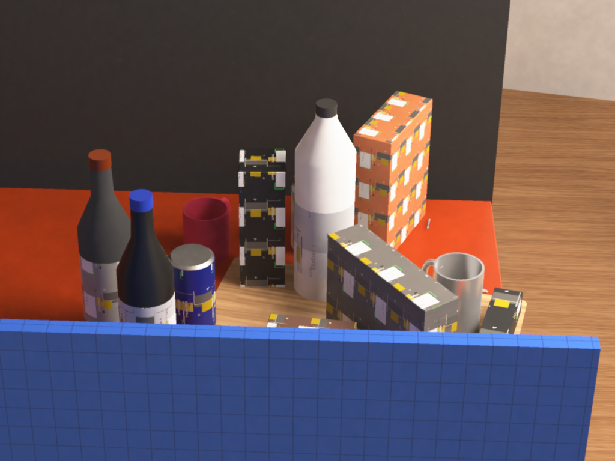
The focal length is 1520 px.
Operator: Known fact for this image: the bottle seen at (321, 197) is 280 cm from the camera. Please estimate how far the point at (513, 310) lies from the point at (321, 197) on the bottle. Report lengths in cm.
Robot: I get 41 cm.
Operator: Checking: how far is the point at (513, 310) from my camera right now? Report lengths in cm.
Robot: It's 283 cm away.
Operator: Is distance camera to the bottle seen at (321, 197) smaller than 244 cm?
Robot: no
